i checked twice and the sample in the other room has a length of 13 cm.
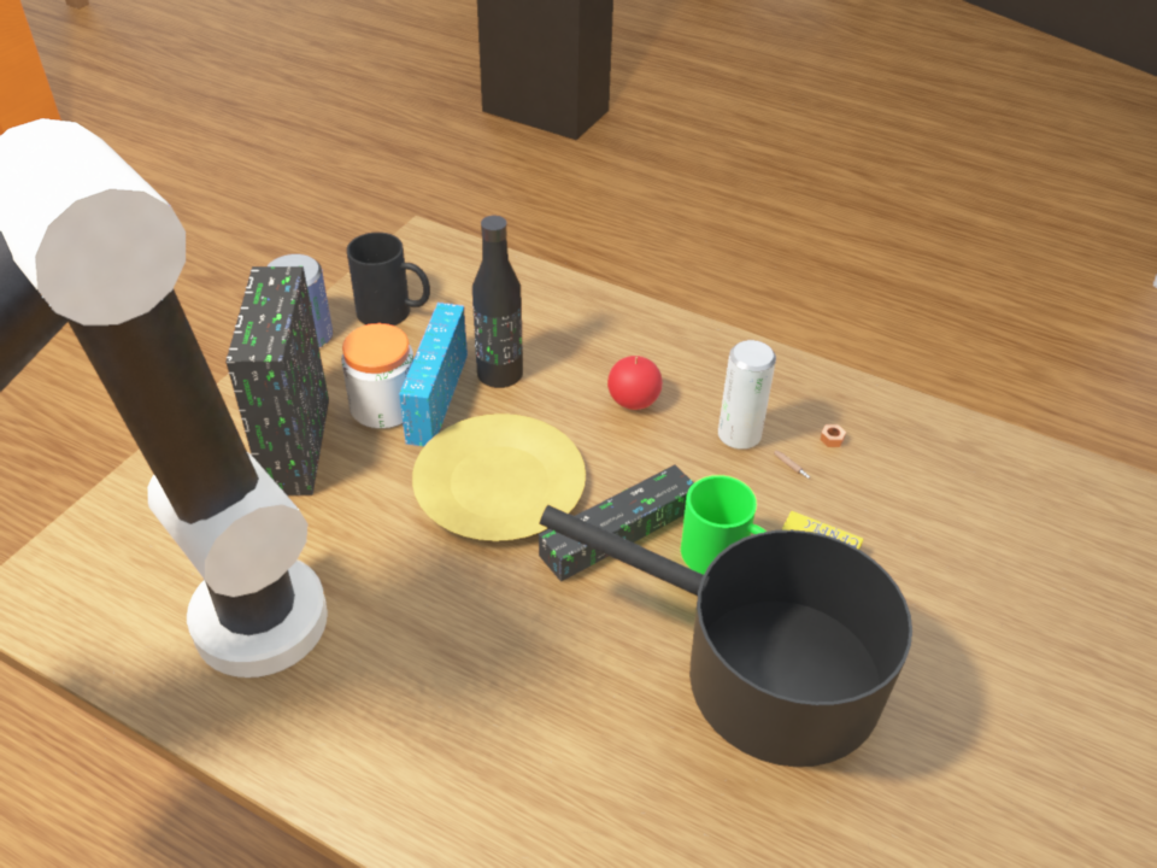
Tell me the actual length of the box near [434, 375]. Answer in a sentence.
Along its longest axis, the box near [434, 375] measures 19.2 cm.
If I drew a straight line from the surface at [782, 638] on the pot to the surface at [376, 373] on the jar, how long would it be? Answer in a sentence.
Taking depth into account, the surface at [782, 638] on the pot and the surface at [376, 373] on the jar are 55 cm apart.
